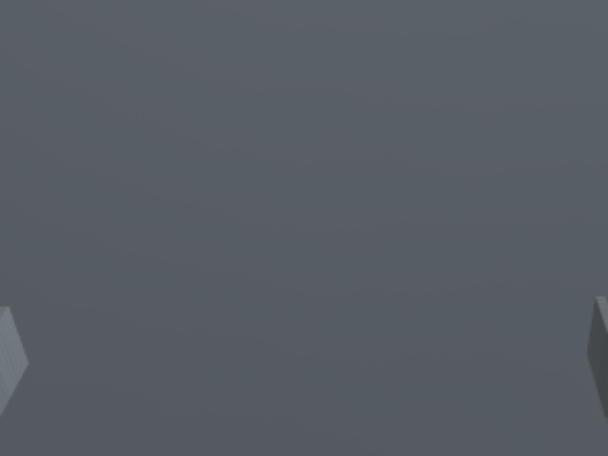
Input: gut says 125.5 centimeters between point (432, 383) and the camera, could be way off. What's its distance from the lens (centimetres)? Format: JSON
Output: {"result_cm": 23.9}
